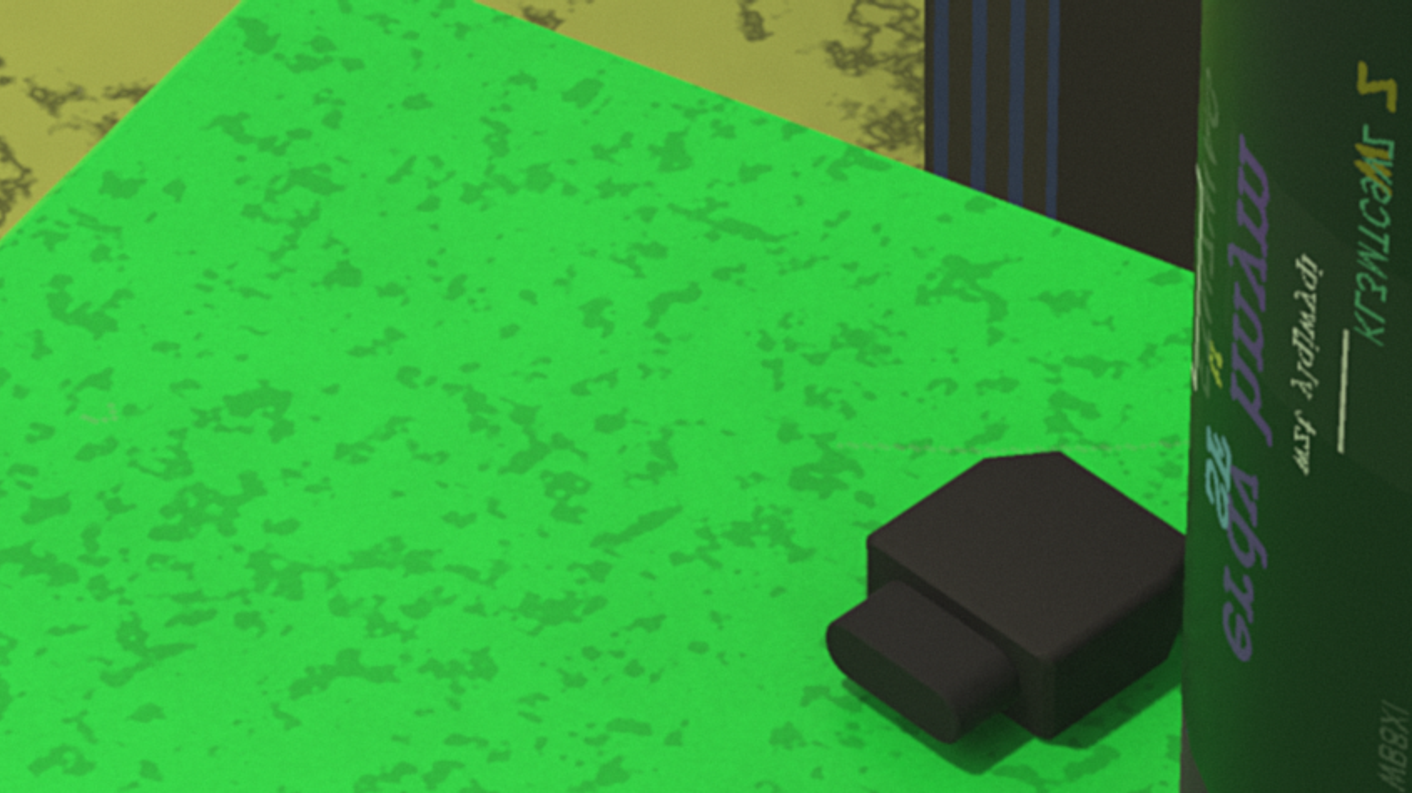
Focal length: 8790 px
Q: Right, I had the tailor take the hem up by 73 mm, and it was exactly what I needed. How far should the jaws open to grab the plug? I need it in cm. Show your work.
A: Distance ≈ 74.1 cm
Edge pixels: (889, 520), (1128, 683)
Size in pixels = √((1128 − 889)² + (683 − 520)²) = 289 px
Physical size = distance × size in pixels / focal length = 74.1 × 289 / 8790 = 2.4 cm
